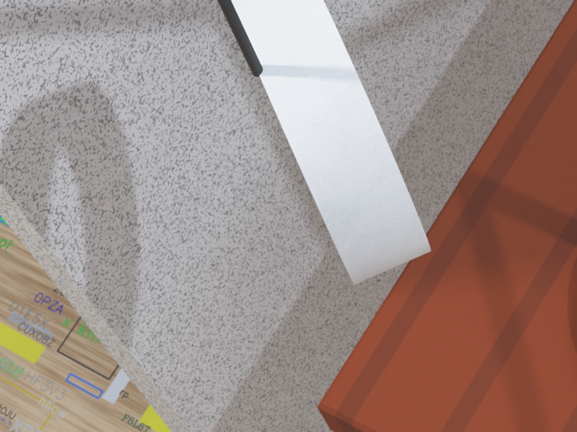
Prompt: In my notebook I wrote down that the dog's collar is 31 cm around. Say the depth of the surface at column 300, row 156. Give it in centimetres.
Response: About 53.1 cm.

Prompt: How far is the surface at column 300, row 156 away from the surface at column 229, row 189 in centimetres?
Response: About 35 cm.

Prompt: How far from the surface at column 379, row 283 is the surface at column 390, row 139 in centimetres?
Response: About 10 cm.

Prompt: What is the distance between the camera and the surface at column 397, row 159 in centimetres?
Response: About 102.5 cm.

